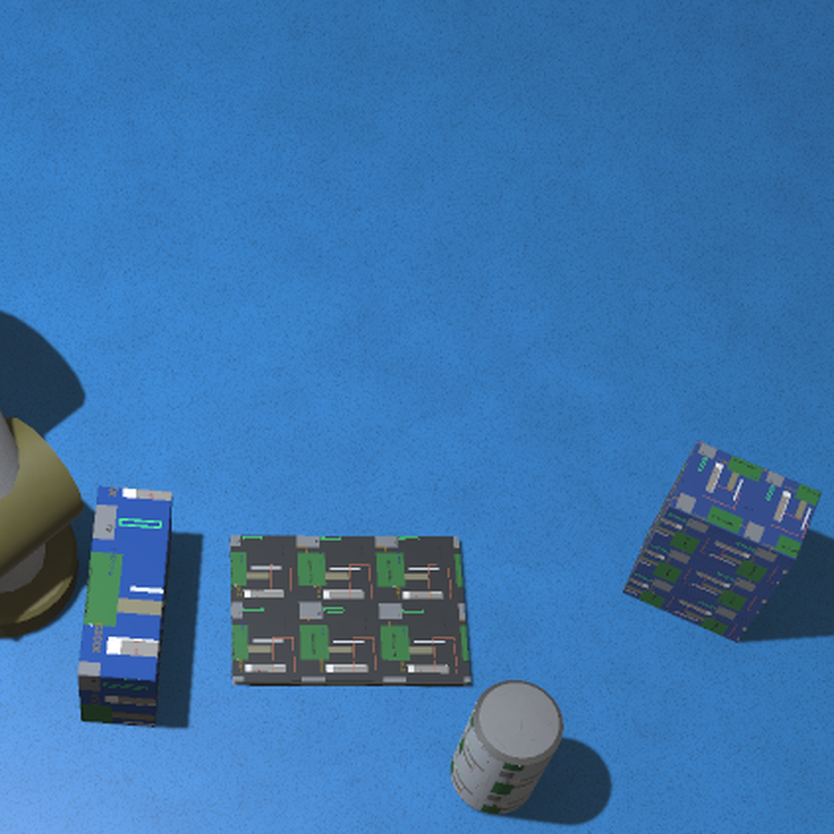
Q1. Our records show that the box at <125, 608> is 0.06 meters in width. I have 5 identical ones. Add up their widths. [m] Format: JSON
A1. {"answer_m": 0.3}

